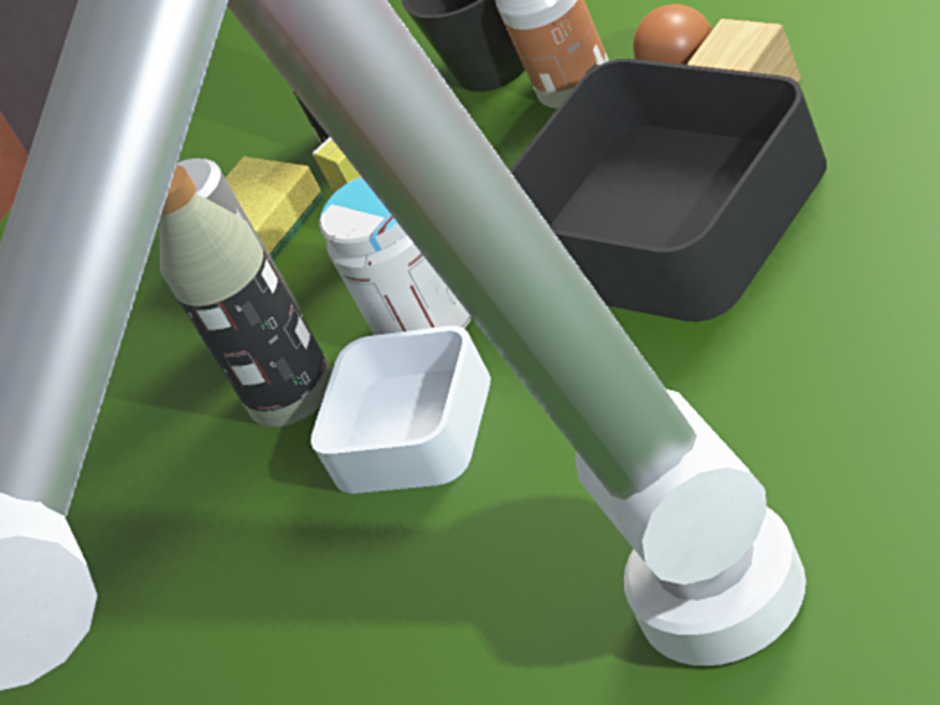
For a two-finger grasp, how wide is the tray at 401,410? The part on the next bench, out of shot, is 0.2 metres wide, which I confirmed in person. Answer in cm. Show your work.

Depth ≈ 140.8 cm
Edges: (318, 418), (483, 401)
Size in the image = √((483 − 318)² + (418 − 401)²) = 166 px
Focal length ≈ 2270 px
Actual size = depth × size in the image ÷ focal length = 140.8 × 166 ÷ 2270 = 10.3 cm
